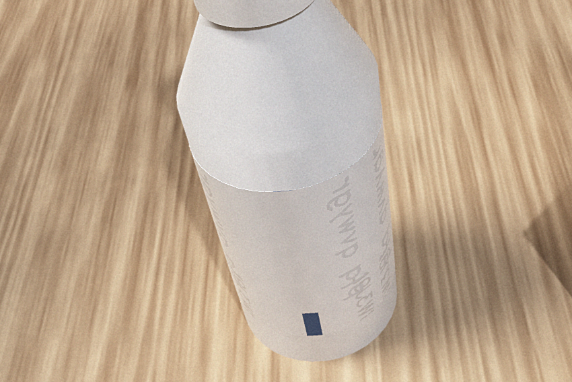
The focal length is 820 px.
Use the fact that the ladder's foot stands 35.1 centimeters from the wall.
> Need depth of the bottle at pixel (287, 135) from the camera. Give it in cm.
Roughly 19 centimeters from the viewpoint.
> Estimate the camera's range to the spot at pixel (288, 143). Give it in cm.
Depth: 19.1 centimeters.
